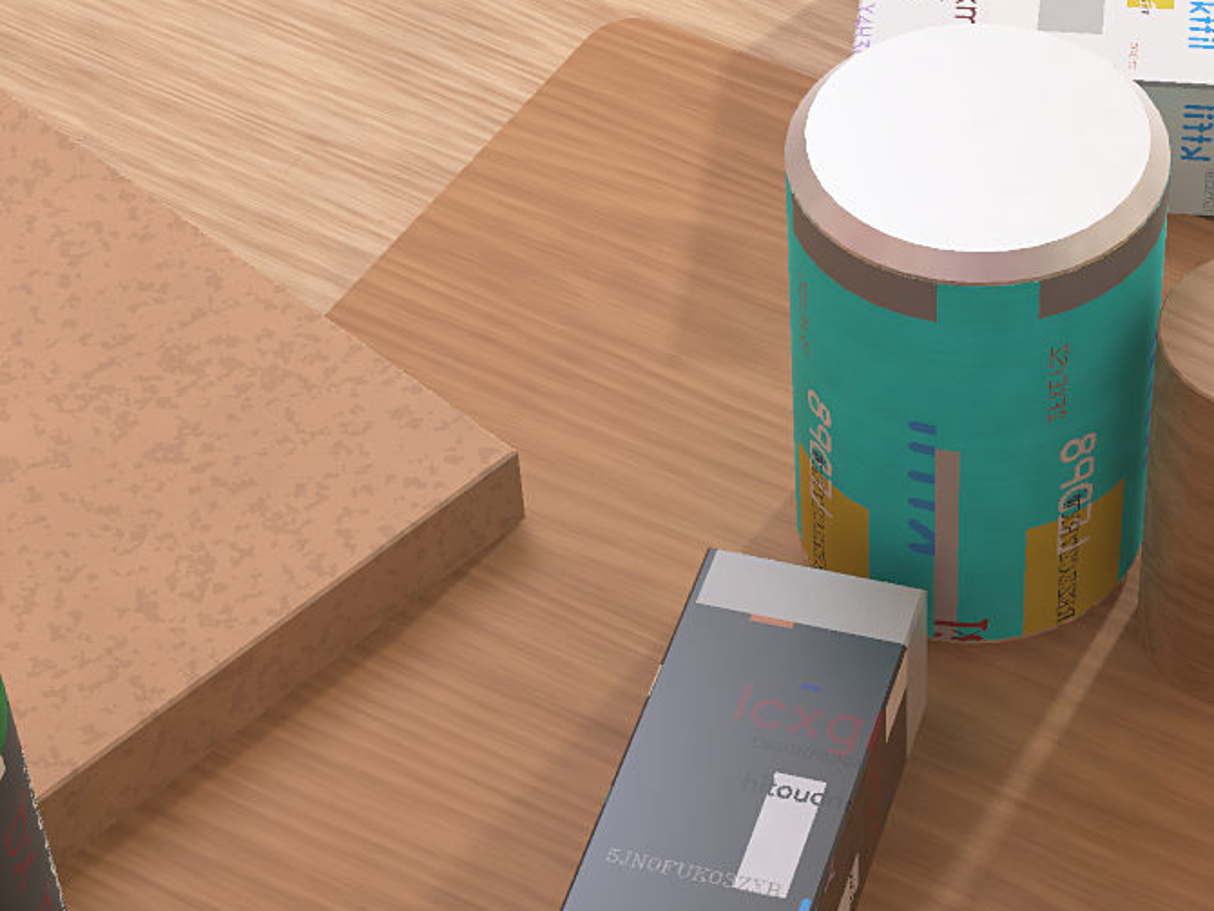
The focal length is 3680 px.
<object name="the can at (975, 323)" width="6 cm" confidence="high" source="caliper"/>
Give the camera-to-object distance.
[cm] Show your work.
Actual size = 6.0 cm (as stated)
Opposite edges: (790, 334), (1155, 334)
Size in pixels = 1155 − 790 = 365 px
Depth = focal length × actual size ÷ size in pixels = 3680 × 6.0 ÷ 365 = 60.5 cm
